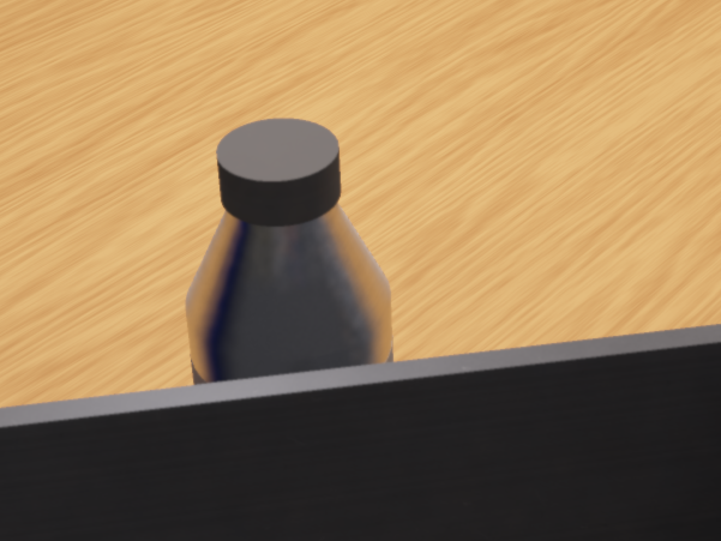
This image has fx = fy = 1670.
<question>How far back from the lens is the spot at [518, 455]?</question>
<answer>394 mm</answer>
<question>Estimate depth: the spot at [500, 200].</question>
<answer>656 mm</answer>
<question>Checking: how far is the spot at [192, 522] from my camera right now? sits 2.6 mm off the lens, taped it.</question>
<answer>2.6 mm can't be right. It looks like about 392 mm.</answer>
